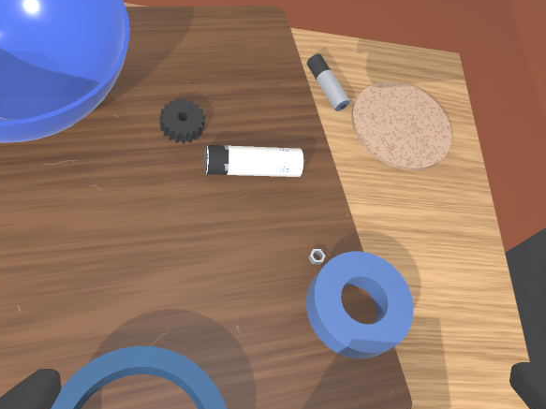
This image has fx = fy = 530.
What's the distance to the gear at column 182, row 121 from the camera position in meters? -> 0.389
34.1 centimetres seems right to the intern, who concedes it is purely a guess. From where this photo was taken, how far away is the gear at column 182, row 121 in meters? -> 0.389
